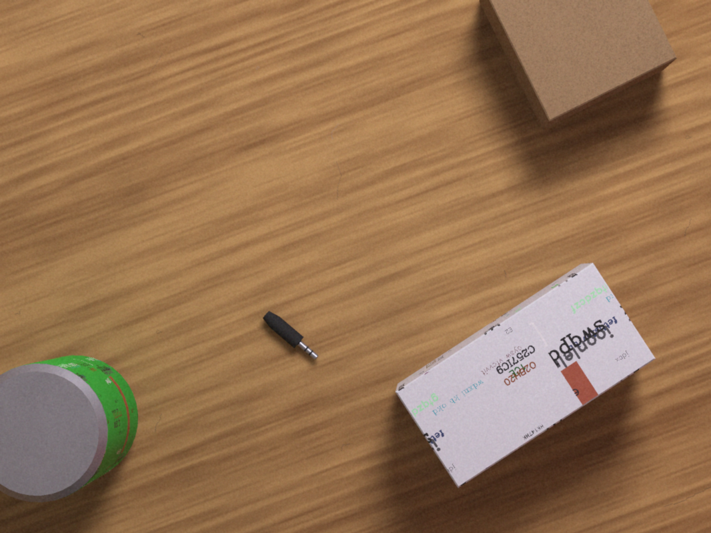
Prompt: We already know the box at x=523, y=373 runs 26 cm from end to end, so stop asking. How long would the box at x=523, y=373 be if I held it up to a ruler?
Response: Using the given value, 26 cm.

